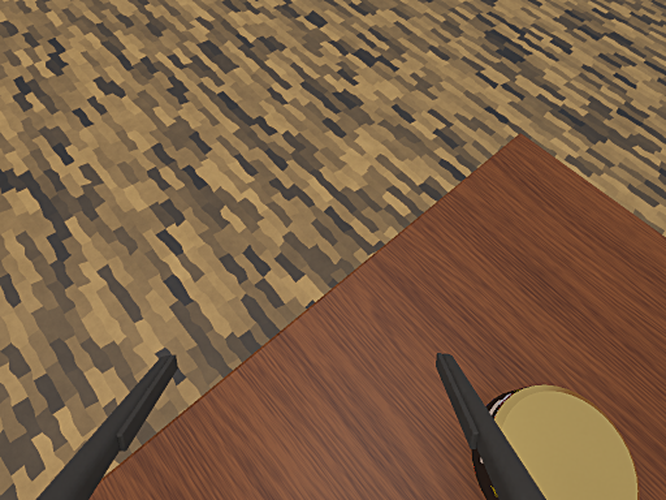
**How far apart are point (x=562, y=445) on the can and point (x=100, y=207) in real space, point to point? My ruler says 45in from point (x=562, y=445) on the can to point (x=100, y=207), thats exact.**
45in

